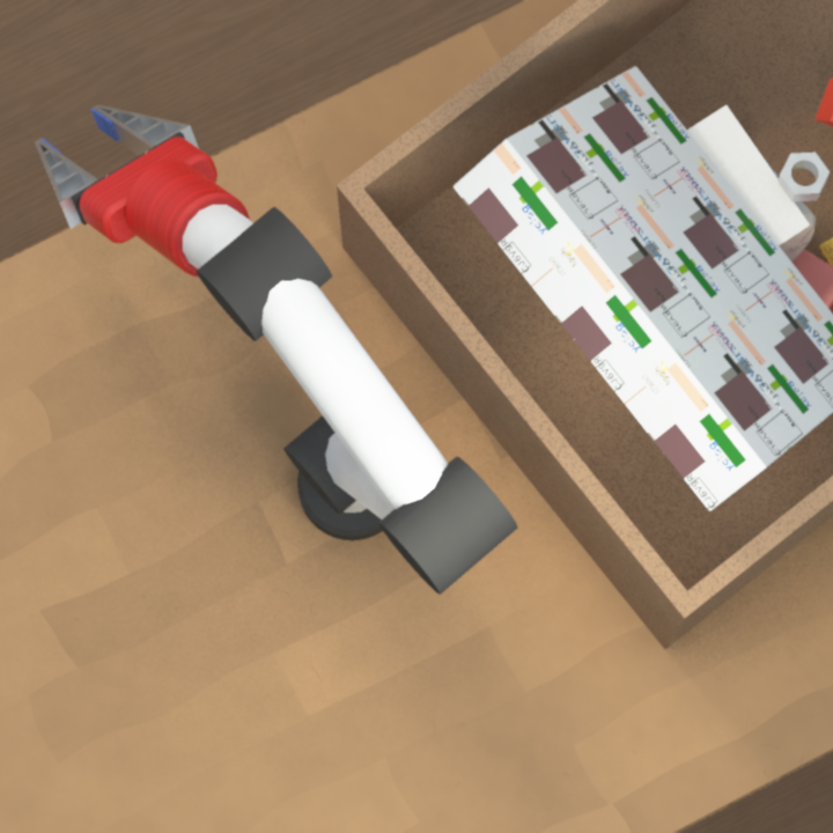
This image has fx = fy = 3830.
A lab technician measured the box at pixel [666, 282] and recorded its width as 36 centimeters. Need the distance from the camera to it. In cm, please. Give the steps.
Real size = 36.0 cm (given)
Edges: (539, 120), (795, 443)
Apparent size = √((795 - 539)² + (443 - 120)²) = 412 px
Distance from the camera = focal length × real size / apparent size = 3830 × 36.0 / 412 = 334.7 cm
